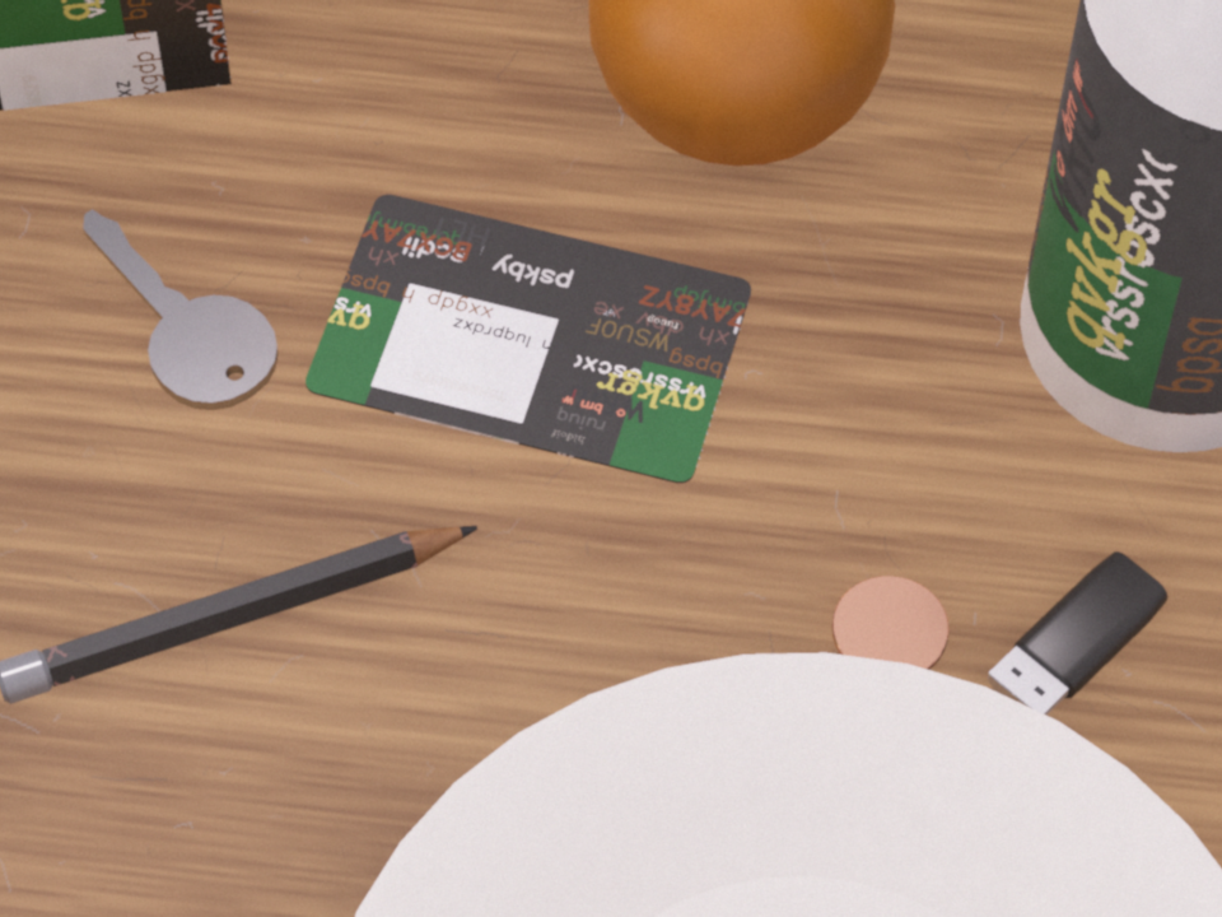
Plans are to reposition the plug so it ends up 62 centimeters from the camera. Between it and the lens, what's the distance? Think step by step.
Real size ~ 1.6 cm
Edges: (1050, 610), (1104, 664)
Size in pixels = sqrt((1104 - 1050)**2 + (664 - 610)**2) = 76 px
Focal length ~ 3490 px
Depth = focal length * real size / size in pixels = 3490 * 1.6 / 76 = 73.5 cm
